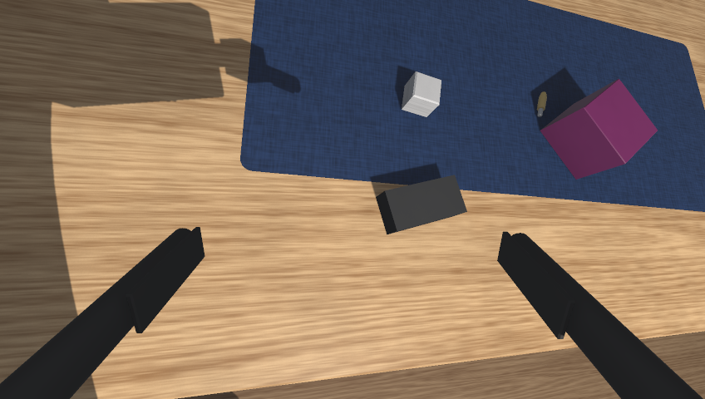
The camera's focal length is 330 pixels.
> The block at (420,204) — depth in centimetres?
31.8 cm.
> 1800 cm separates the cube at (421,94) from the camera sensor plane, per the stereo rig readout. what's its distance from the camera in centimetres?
Roughly 34.2 cm. The 1800 cm figure must have the wrong number or unit.
